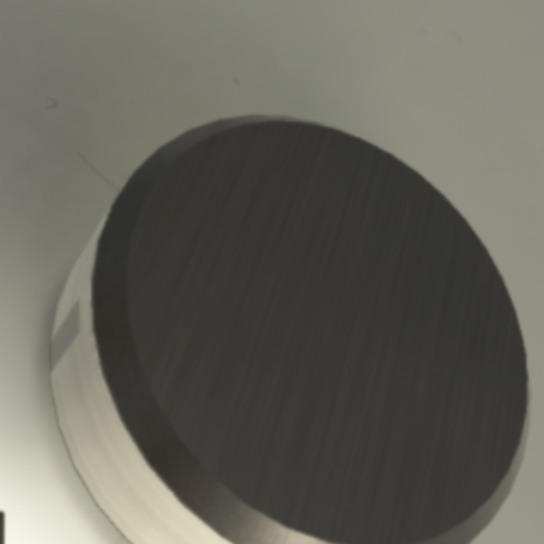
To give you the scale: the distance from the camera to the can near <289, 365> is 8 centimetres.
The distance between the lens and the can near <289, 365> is 8 centimetres.
